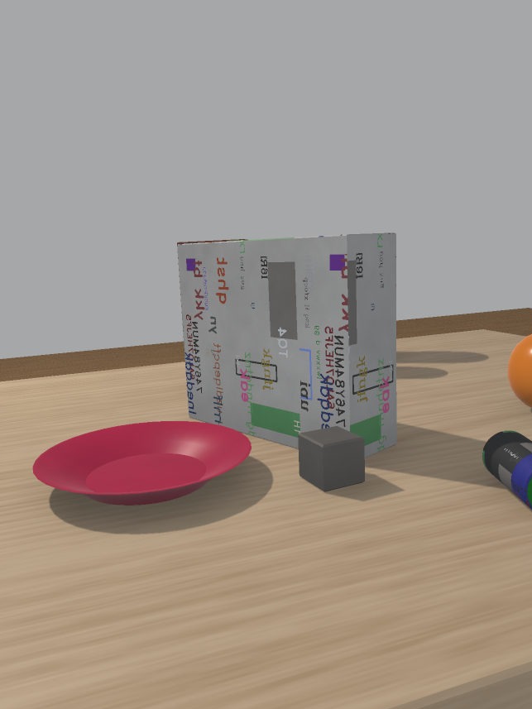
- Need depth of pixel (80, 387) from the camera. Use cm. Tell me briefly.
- Maybe 74 centimeters.
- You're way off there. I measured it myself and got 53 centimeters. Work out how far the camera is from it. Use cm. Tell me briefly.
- Depth: 53 centimeters.
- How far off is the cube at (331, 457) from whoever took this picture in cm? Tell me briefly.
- It's 28.4 centimeters away.
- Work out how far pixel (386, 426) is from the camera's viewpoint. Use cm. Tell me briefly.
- Depth: 34 centimeters.
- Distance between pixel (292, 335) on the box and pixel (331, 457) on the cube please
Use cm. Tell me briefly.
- It comes to 8 centimeters.
